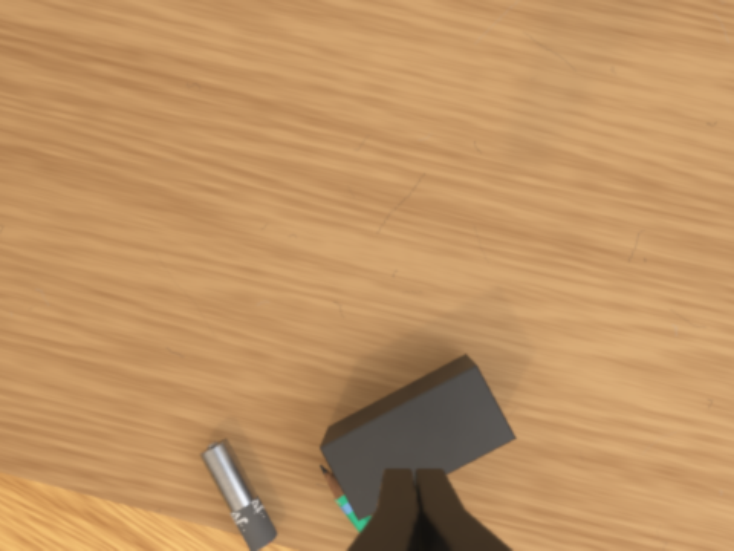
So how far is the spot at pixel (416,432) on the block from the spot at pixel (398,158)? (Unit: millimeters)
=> about 124 millimetres
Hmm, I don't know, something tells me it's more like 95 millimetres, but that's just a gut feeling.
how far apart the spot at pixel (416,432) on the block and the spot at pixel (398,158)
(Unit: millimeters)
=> about 124 millimetres
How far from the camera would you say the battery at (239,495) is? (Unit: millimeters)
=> about 273 millimetres
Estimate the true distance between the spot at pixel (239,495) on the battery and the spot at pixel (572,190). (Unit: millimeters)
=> about 206 millimetres
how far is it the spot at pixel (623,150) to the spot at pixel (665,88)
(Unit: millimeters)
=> about 35 millimetres
